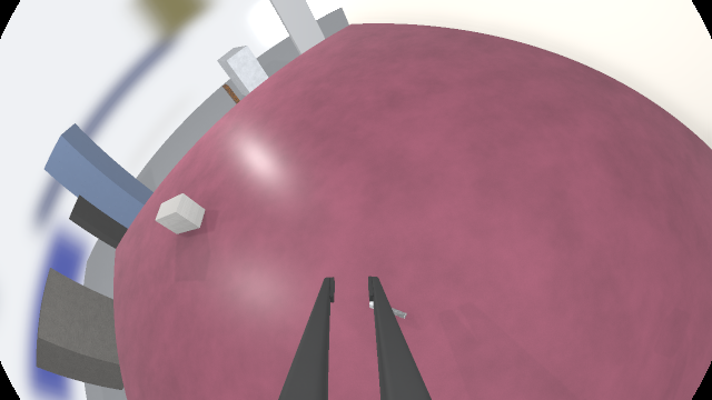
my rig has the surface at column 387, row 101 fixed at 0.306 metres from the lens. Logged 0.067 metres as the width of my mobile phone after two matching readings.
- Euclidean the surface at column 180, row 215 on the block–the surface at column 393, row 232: 0.285 metres
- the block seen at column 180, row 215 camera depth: 0.277 metres
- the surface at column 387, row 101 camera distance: 0.306 metres
